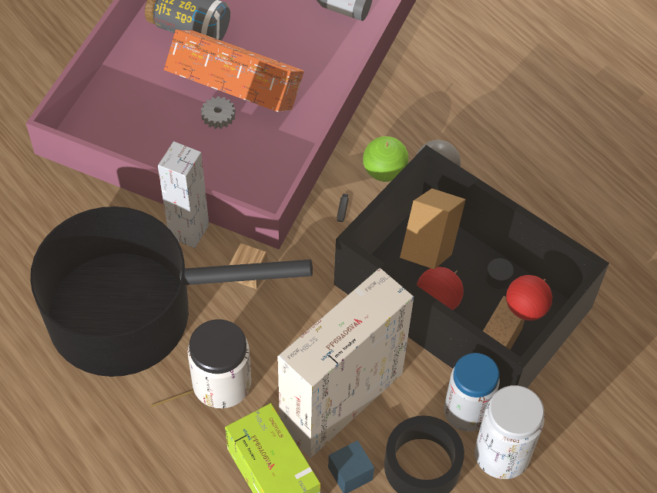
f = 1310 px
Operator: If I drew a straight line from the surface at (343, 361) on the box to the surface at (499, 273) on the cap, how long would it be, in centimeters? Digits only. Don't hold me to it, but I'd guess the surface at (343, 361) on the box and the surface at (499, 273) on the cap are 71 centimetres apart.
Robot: 36
